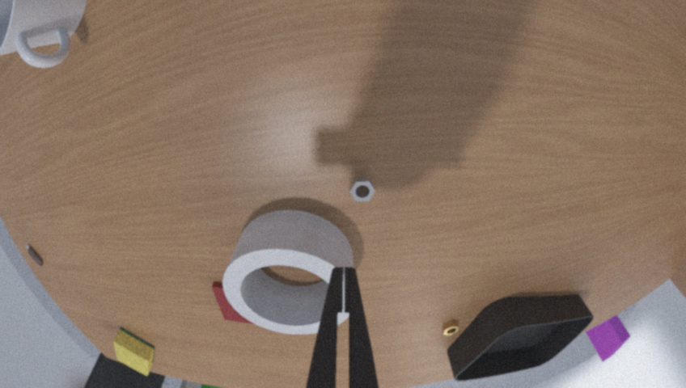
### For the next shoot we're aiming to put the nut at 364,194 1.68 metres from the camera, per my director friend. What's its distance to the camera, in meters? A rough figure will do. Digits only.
0.2

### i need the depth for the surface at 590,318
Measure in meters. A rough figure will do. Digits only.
0.28

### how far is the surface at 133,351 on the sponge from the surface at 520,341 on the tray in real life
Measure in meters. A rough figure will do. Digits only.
0.66

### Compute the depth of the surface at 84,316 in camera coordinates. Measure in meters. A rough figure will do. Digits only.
0.34

